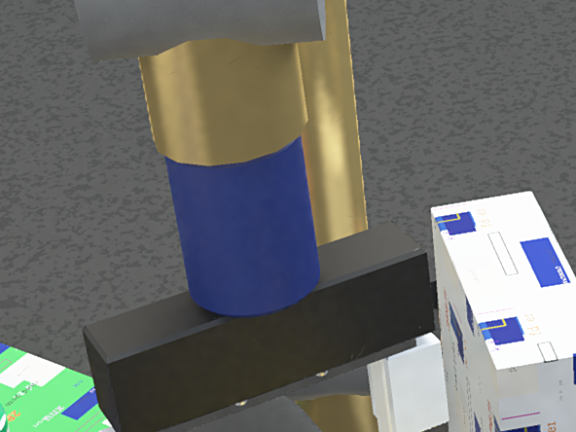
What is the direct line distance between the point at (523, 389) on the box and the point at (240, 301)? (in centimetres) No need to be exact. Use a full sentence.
The point at (523, 389) on the box and the point at (240, 301) are 31 centimetres apart.

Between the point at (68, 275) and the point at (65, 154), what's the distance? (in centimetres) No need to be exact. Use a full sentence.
A straight line from the point at (68, 275) to the point at (65, 154) would be 20 centimetres long.

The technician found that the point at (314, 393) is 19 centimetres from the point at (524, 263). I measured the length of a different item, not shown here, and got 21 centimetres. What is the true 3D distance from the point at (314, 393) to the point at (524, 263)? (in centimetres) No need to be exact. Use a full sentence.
The straight-line distance between the point at (314, 393) and the point at (524, 263) is 19 centimetres.

